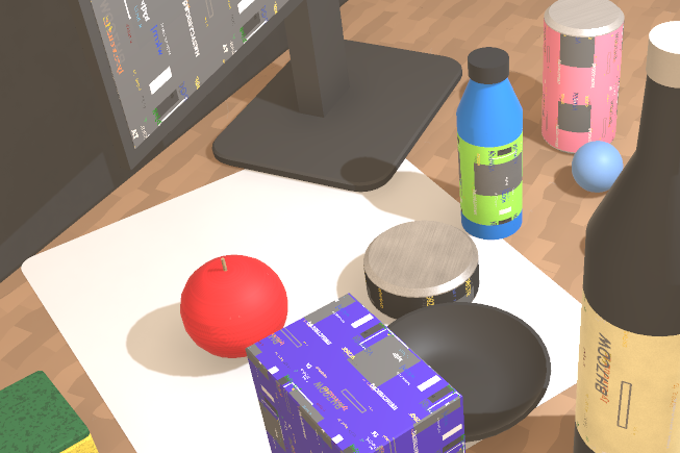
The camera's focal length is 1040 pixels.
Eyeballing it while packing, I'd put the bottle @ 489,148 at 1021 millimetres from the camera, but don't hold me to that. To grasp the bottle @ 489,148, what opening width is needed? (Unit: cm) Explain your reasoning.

Distance: about 77.8 cm
Endpoints: (457, 143), (522, 143)
Apparent size = 522 - 457 = 65 px
Physical size = distance * apparent size / focal length = 77.8 * 65 / 1040 = 4.9 cm
